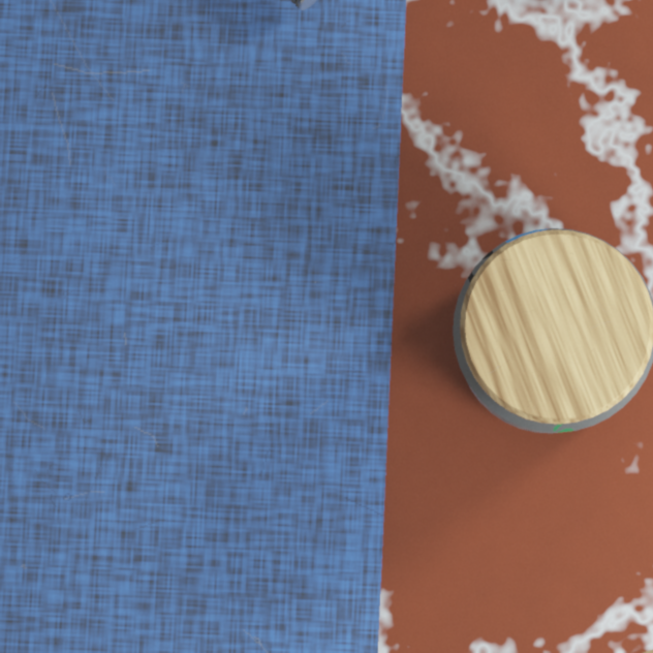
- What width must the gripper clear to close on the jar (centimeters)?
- Approx. 7.8 centimeters.
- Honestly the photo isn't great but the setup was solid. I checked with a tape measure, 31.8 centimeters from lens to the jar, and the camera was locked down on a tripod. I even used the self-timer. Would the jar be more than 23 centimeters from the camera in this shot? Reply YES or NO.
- YES.
